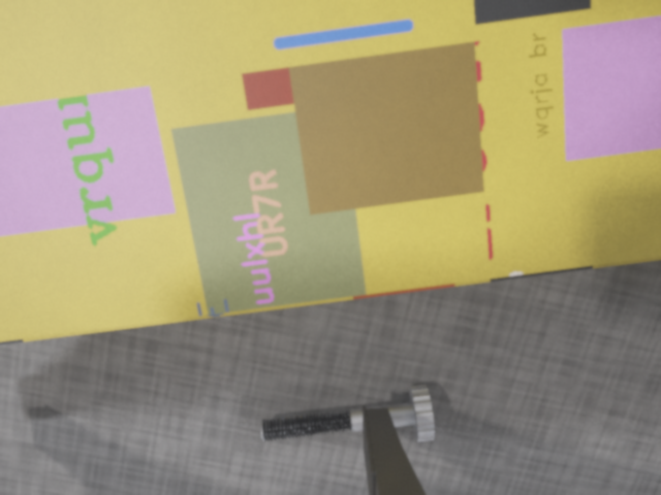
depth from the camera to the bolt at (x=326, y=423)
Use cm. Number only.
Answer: 12.8
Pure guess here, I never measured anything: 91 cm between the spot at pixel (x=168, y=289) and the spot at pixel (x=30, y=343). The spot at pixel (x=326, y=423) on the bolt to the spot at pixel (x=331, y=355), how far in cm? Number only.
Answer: 1.5
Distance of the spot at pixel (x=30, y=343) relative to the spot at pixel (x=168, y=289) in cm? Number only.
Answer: 4.5
